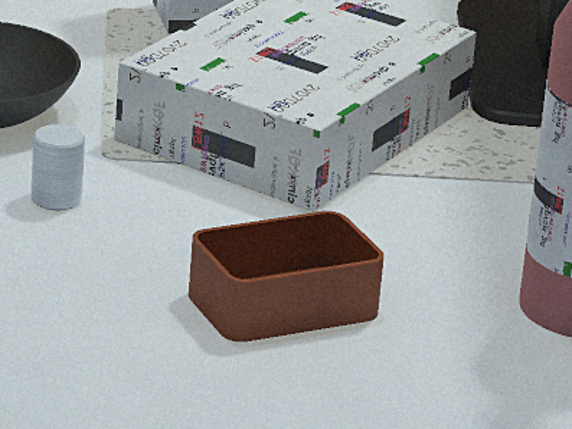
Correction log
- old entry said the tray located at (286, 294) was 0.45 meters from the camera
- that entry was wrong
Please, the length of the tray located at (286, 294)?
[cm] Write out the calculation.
Depth ≈ 157.3 cm
Endpoints: (189, 290), (382, 261)
Size in the image = √((382 − 189)² + (290 − 261)²) = 195 px
Focal length ≈ 2590 px
Real size = depth × size in the image / focal length = 157.3 × 195 / 2590 = 11.8 cm
